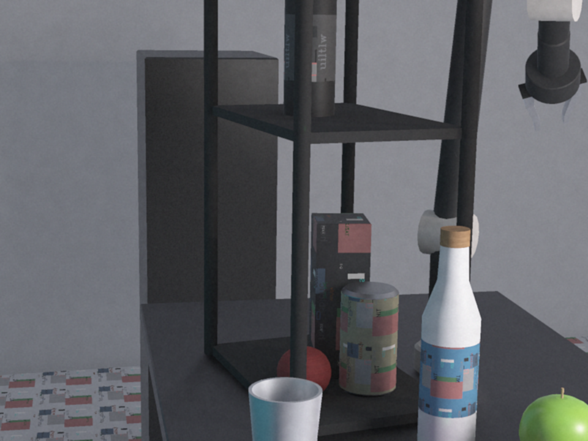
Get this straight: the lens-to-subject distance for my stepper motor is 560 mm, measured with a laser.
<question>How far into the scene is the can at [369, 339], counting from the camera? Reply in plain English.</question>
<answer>In camera coordinates, the can at [369, 339] has a depth of 1231 mm.</answer>
